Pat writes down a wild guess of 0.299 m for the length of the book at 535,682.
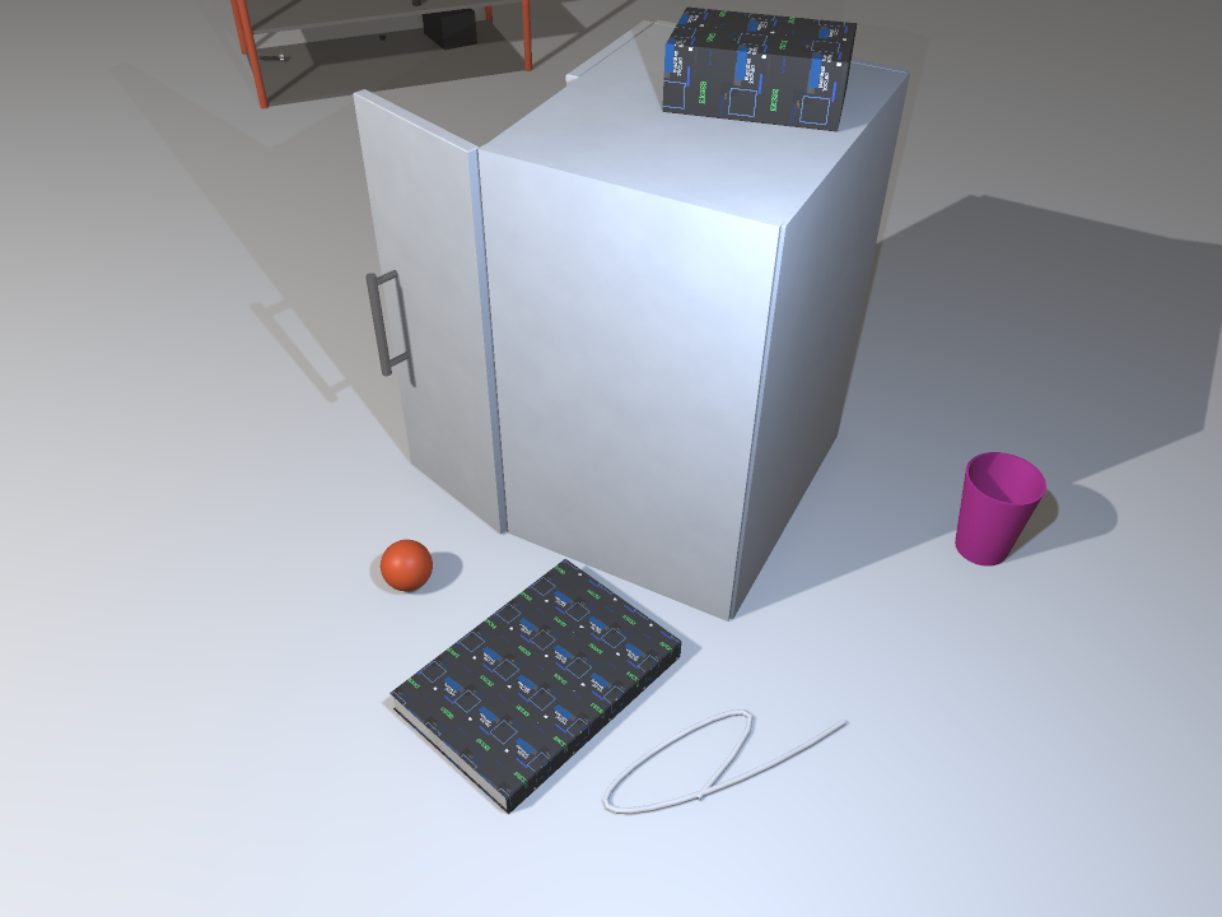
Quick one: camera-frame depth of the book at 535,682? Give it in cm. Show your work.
Real size ≈ 24.7 cm
Edge pixels: (445, 757), (620, 597)
Apparent size = √((620 − 445)² + (757 − 597)²) = 237 px
Focal length ≈ 1060 px
Distance = focal length × real size / apparent size = 1060 × 24.7 / 237 = 110.5 cm
